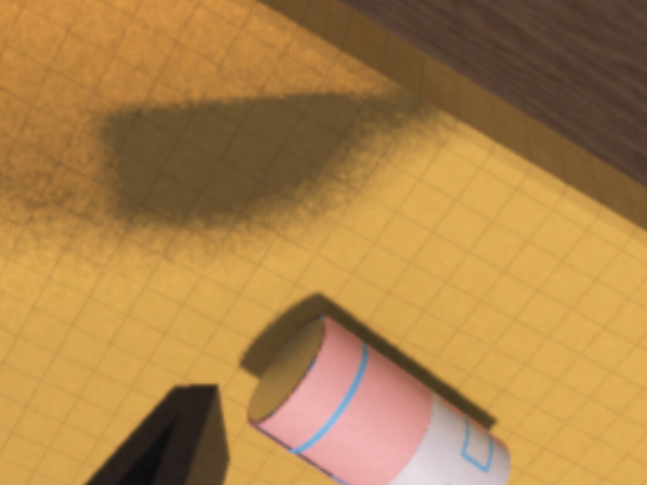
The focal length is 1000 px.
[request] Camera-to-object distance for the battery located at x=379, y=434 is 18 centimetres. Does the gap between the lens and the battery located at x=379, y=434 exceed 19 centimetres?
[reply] No
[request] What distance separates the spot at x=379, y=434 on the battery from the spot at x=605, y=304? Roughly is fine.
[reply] 5 centimetres
